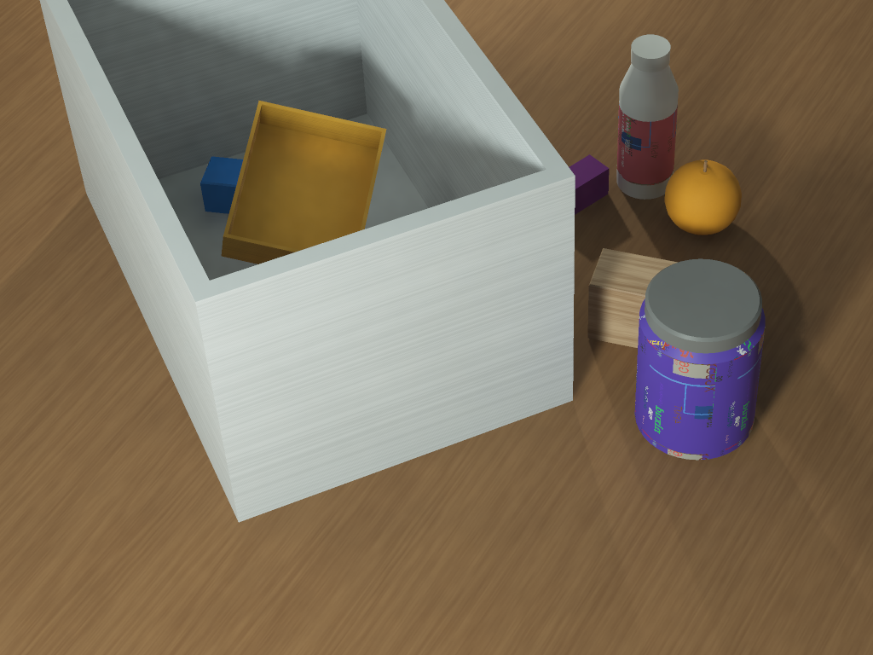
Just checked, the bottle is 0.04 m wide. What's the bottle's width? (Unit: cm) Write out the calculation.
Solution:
Actual size ≈ 4.0 cm (from the question)
So the width is 4.0 cm.
